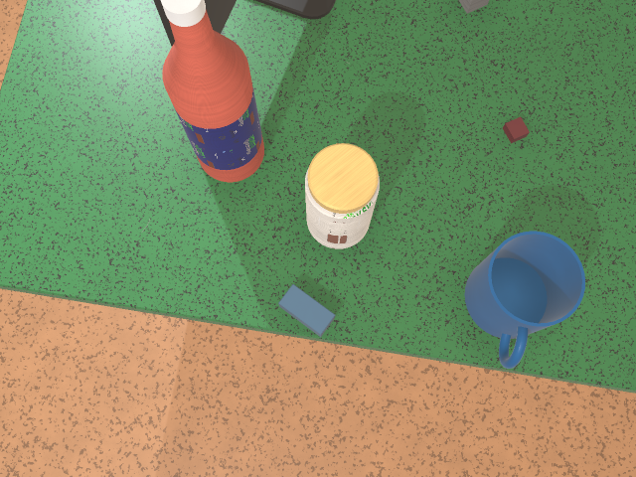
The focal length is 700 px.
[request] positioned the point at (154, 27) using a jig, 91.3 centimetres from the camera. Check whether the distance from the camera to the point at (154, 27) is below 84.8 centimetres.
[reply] No.
